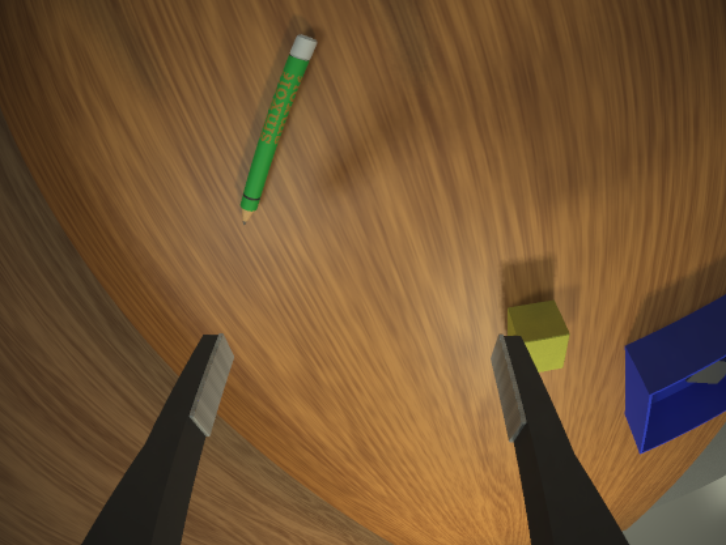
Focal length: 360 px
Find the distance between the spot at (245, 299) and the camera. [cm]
23.4 centimetres.
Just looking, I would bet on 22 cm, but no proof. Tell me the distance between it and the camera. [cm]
23.4 centimetres.
